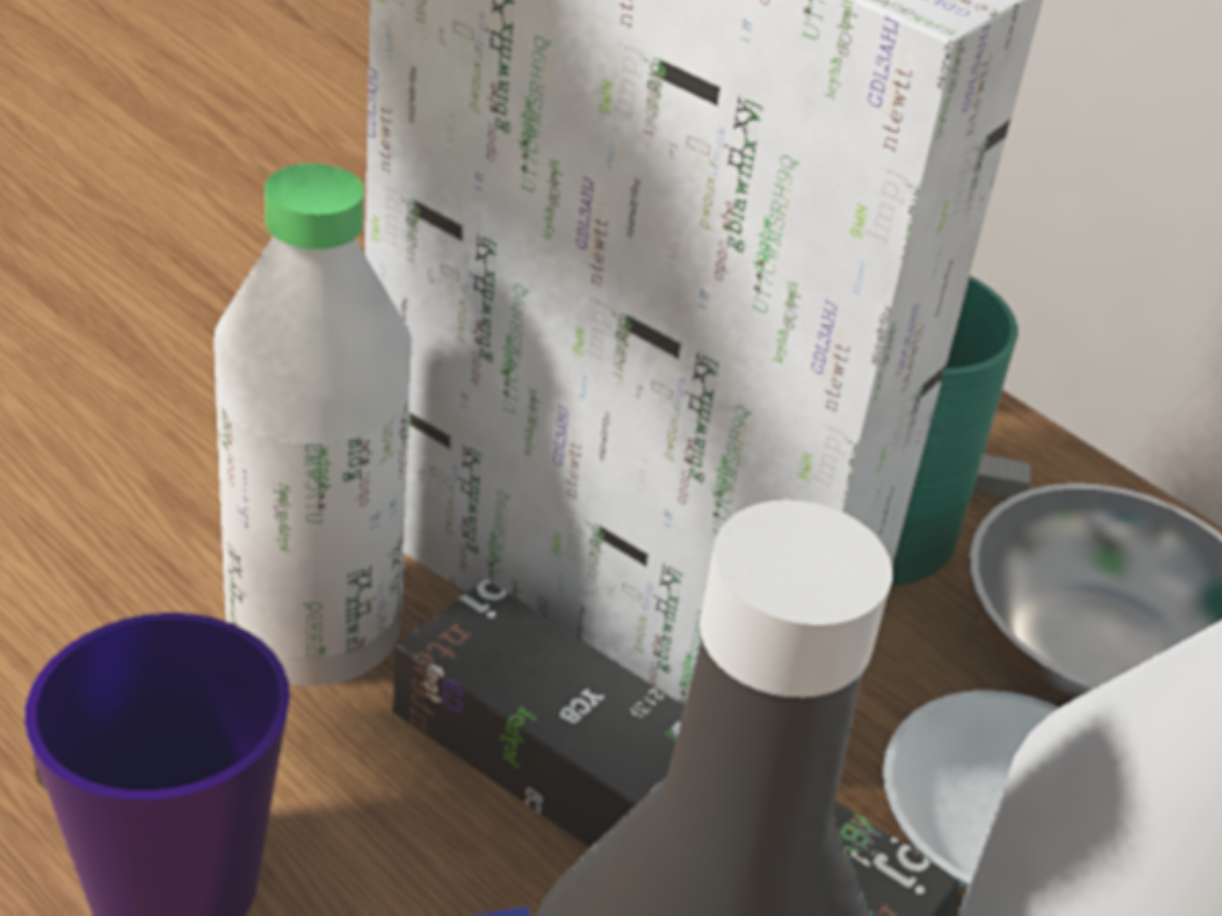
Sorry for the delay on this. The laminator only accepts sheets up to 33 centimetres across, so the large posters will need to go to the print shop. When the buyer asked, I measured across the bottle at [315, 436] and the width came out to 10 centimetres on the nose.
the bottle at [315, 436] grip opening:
10 centimetres.
